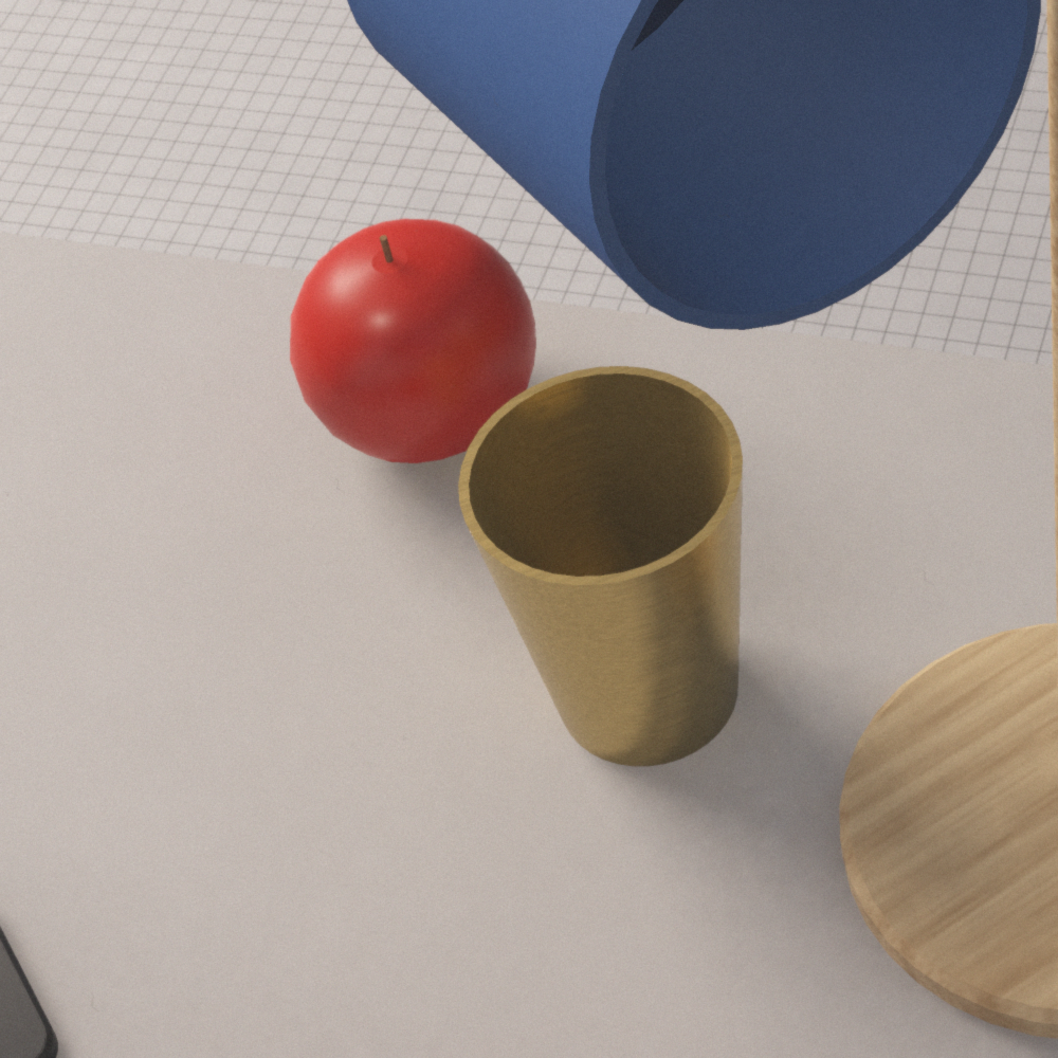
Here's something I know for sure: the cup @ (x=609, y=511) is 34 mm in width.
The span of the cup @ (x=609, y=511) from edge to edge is 34 mm.
